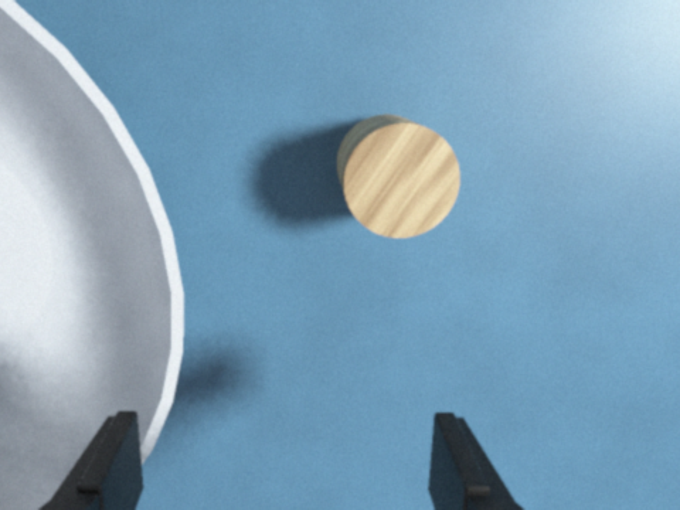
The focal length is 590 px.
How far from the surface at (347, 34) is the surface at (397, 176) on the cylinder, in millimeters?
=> Estimated: 52 mm.
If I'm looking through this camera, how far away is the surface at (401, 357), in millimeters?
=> Depth: 208 mm.
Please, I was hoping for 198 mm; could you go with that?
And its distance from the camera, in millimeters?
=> Its depth is about 208 mm.
